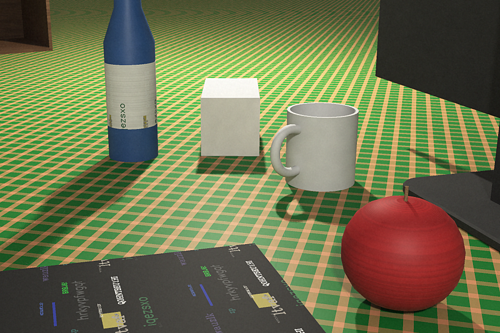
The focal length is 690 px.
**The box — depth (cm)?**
about 81.9cm

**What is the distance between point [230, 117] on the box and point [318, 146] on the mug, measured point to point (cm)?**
about 15.4cm

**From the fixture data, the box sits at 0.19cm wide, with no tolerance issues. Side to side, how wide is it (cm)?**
That 0.19cm doesn't fit this picture. I'd estimate 7cm.

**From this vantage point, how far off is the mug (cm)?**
about 69.5cm

